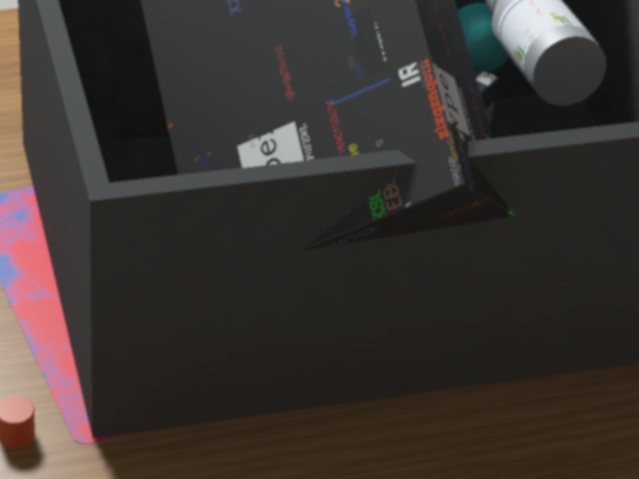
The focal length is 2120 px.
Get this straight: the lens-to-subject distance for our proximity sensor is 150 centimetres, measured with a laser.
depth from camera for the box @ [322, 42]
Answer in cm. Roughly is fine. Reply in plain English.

Along the camera's viewing axis, the box @ [322, 42] is 112 centimetres out.

